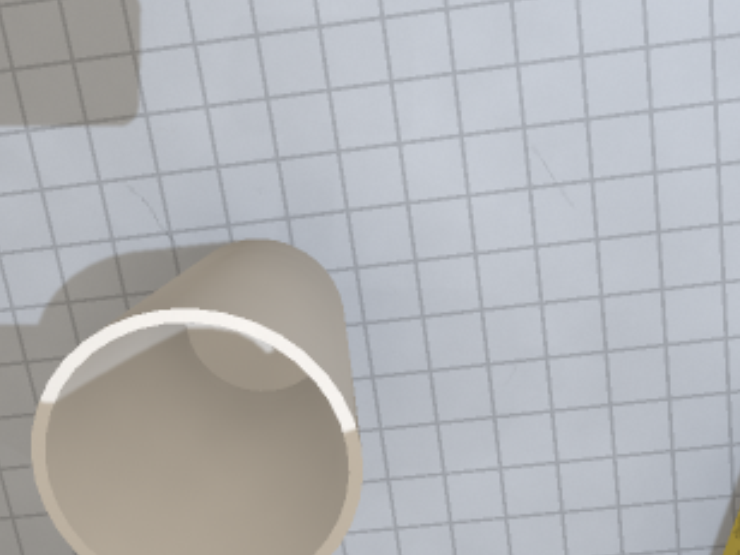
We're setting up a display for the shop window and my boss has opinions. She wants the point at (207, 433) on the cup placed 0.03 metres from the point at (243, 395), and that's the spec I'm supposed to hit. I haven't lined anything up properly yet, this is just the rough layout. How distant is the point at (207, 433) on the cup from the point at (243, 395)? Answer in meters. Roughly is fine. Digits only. 0.02
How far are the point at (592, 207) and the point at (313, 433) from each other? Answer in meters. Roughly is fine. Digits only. 0.1
